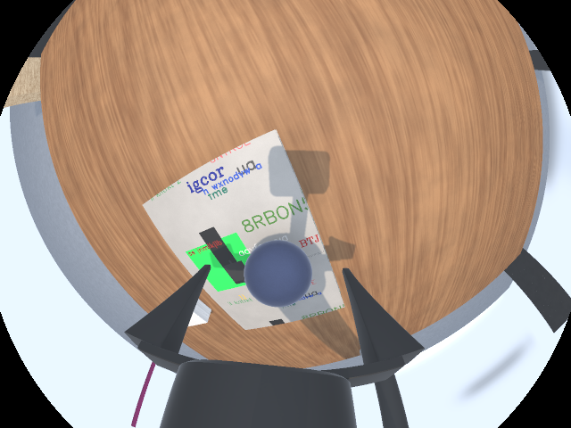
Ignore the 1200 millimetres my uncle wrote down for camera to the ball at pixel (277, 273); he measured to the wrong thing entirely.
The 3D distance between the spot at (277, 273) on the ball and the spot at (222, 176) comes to 97 millimetres.
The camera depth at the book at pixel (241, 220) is 180 millimetres.
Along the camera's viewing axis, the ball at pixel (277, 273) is 138 millimetres out.
